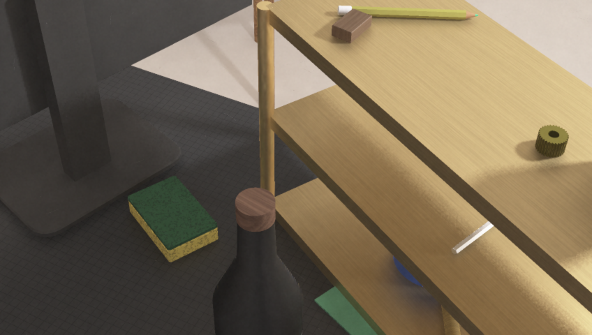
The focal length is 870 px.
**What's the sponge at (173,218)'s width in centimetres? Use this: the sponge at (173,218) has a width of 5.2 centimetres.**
5.2

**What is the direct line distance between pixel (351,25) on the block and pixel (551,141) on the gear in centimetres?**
16.8

